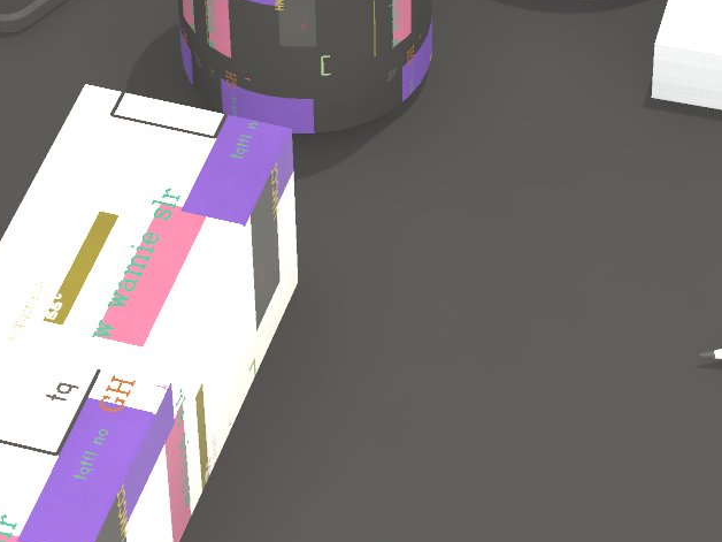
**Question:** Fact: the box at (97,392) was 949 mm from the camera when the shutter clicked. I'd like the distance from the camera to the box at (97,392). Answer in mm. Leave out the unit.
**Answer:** 949

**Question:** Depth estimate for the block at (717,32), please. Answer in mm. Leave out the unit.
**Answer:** 1101

